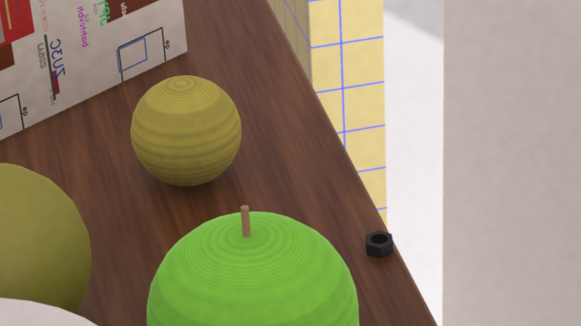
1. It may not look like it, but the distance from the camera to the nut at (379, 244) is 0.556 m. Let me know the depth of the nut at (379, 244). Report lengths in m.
0.556 m.
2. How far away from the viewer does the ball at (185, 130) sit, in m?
Approximately 0.577 m.
